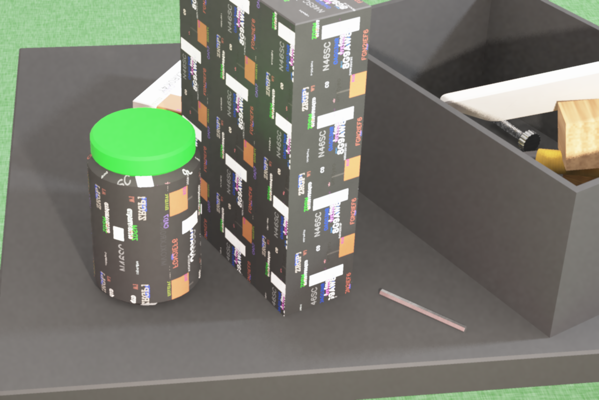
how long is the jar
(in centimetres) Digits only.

14

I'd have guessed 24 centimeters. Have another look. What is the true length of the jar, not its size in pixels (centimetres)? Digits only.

14

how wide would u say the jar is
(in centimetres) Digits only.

8

